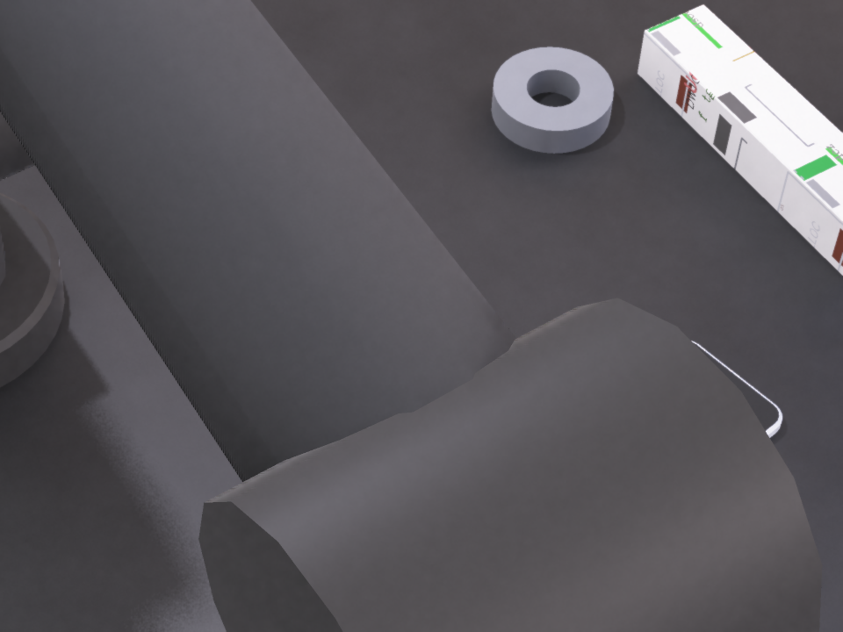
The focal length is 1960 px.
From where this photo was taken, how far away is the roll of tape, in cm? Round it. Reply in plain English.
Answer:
I'd say 116 cm.
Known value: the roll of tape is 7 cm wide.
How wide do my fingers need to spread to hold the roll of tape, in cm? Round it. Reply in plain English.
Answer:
7 cm
